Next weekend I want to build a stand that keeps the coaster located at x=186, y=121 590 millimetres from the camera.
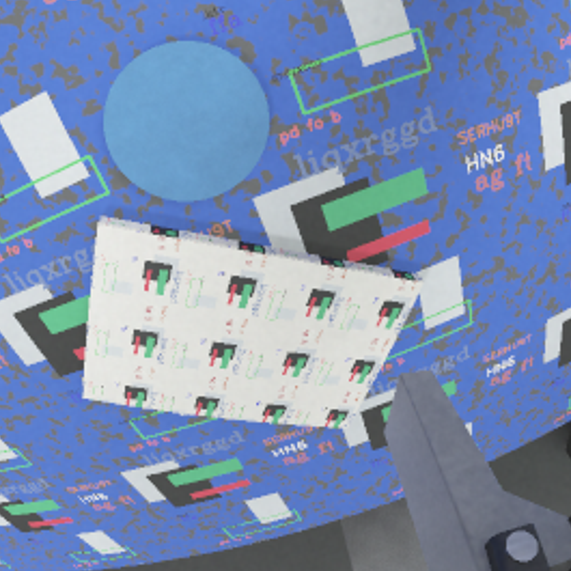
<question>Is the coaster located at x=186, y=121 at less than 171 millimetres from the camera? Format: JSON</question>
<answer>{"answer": false}</answer>
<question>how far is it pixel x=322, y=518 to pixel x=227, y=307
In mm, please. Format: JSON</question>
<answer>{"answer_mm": 346}</answer>
